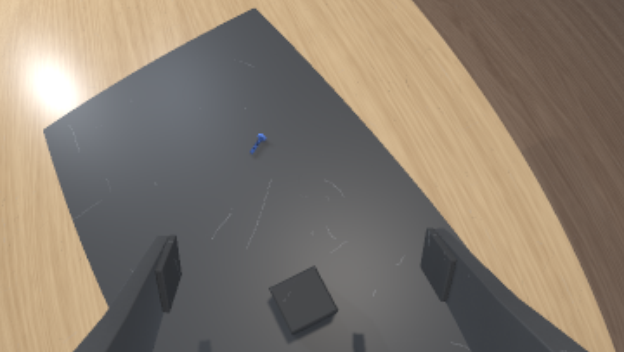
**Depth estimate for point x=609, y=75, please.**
125.8 cm

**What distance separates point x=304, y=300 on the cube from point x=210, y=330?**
7.7 cm

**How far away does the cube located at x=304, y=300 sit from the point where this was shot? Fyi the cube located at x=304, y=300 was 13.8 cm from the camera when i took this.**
13.8 cm

